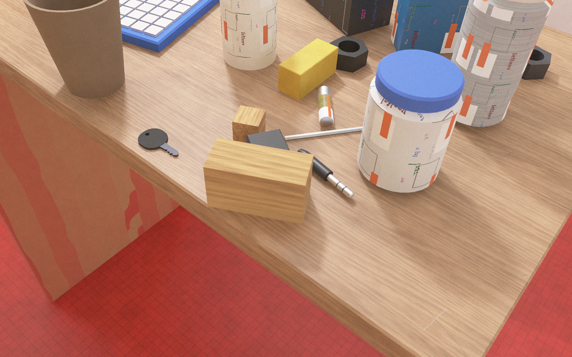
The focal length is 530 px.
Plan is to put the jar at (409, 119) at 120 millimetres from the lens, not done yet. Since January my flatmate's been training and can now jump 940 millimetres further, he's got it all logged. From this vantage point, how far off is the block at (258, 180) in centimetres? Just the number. 41.5
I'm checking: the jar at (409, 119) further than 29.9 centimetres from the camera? Yes
